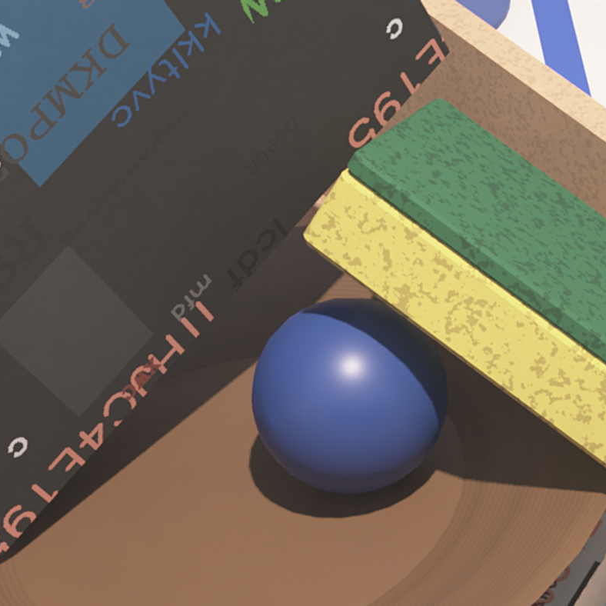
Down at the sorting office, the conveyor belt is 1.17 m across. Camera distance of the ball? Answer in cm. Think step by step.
Actual size ≈ 5.5 cm
Opposite edges: (270, 338), (427, 455)
Size in pixels = √((427 - 270)² + (455 - 338)²) = 196 px
Focal length ≈ 2110 px
Distance = focal length × actual size / size in pixels = 2110 × 5.5 / 196 = 59.2 cm
